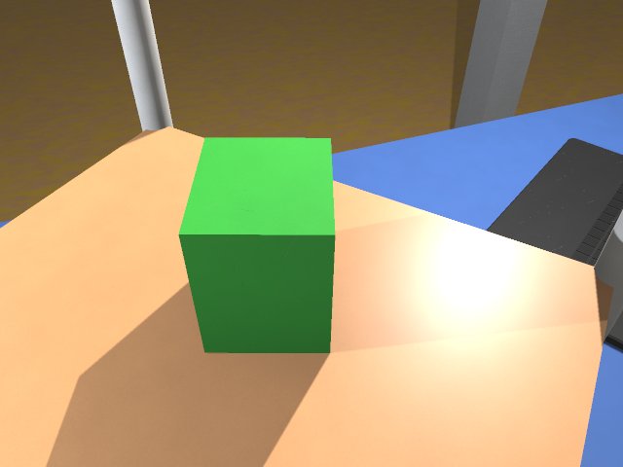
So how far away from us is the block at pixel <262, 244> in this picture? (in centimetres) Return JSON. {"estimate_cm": 17.2}
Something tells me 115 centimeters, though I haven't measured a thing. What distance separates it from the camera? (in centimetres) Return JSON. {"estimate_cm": 17.2}
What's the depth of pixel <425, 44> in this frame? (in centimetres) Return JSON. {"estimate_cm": 268.6}
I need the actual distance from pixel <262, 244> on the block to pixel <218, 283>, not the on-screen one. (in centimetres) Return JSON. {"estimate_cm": 2.4}
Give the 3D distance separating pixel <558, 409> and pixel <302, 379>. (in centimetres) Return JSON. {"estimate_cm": 9.3}
